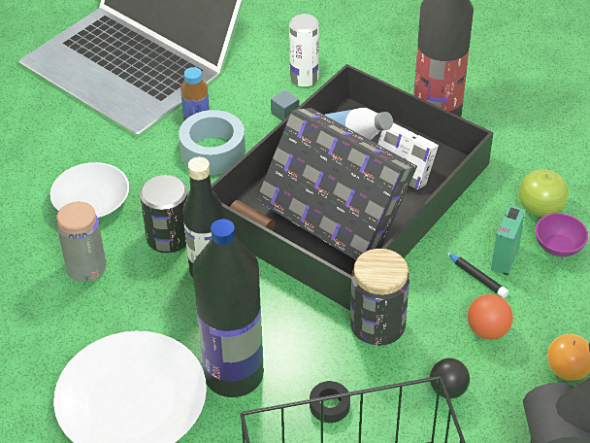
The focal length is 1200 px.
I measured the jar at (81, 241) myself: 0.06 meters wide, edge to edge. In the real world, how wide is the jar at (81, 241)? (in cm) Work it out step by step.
Actual span = 6.0 cm (your figure)
No estimate is needed, so the answer is 6.0 cm.
